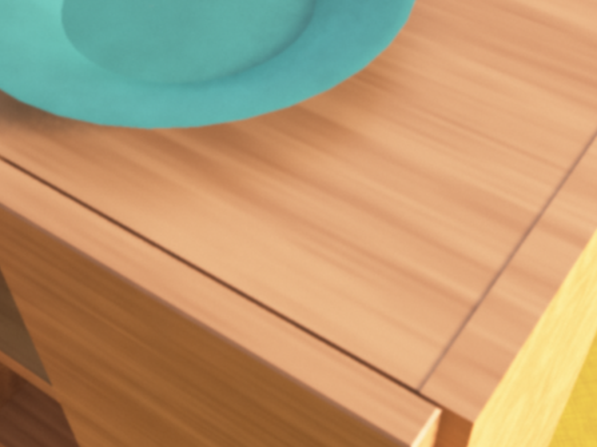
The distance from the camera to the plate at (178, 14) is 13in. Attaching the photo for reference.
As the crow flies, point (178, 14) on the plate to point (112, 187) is 3in.
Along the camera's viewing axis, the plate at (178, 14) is 13in out.
